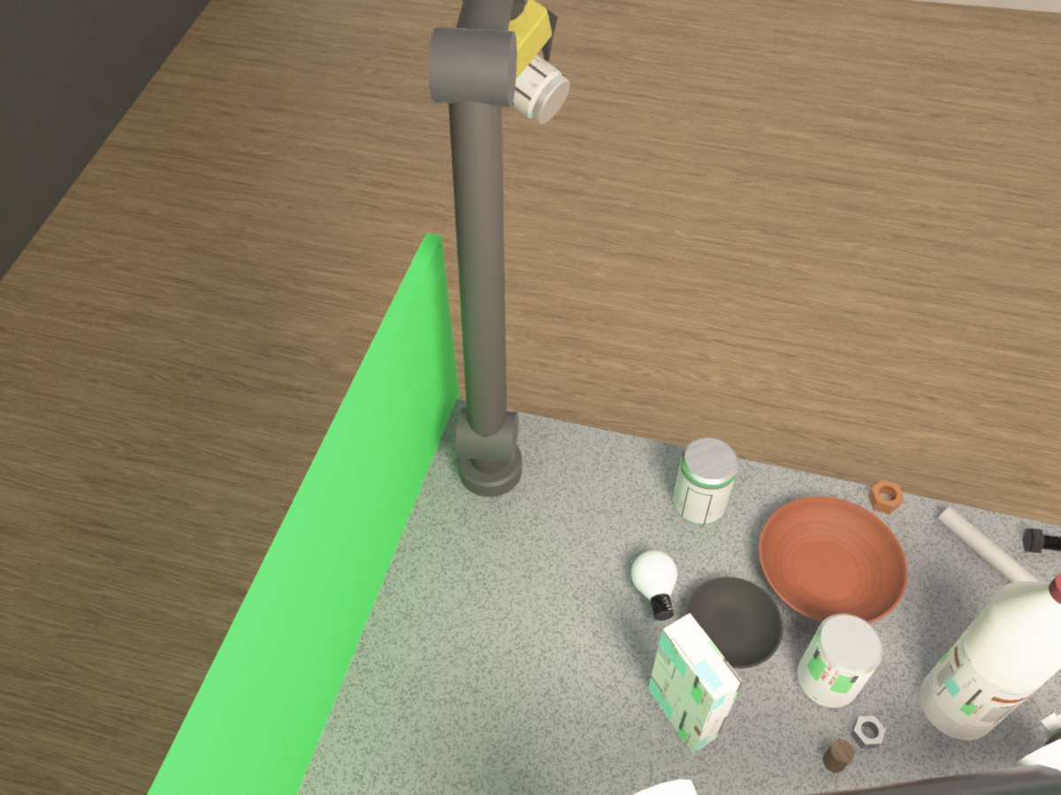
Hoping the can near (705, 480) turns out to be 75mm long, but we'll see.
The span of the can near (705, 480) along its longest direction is 123mm.
